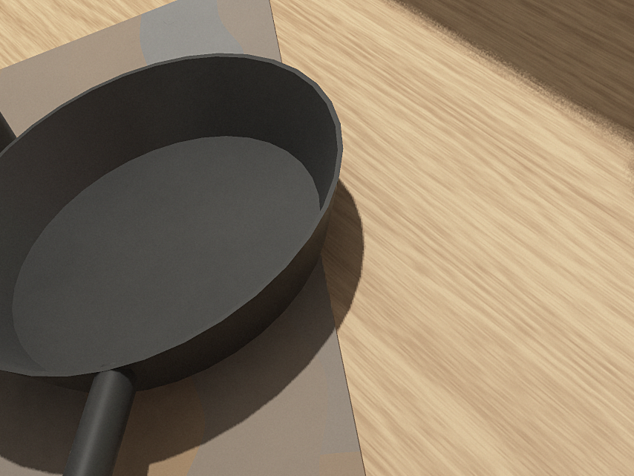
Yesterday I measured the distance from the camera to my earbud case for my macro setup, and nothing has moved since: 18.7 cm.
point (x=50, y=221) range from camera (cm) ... 91.8
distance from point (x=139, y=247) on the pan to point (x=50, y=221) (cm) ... 7.5
